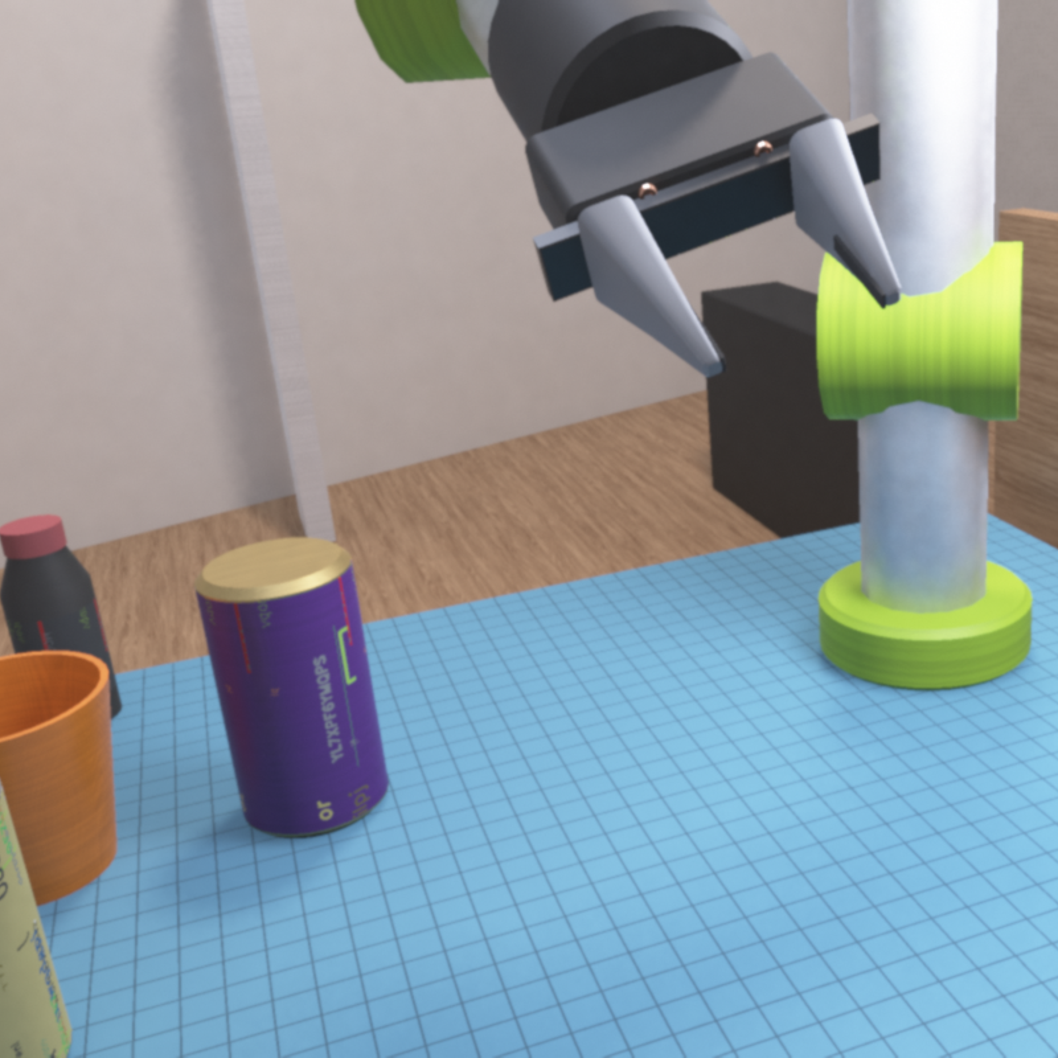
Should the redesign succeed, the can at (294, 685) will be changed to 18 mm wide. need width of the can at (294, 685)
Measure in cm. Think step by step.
Distance ≈ 56.5 cm
Edge pixels: (220, 702), (369, 673)
Apparent span = √((369 − 220)² + (702 − 673)²) = 152 px
Focal length ≈ 1290 px
Real span = distance × apparent span ÷ focal length = 56.5 × 152 ÷ 1290 = 6.7 cm
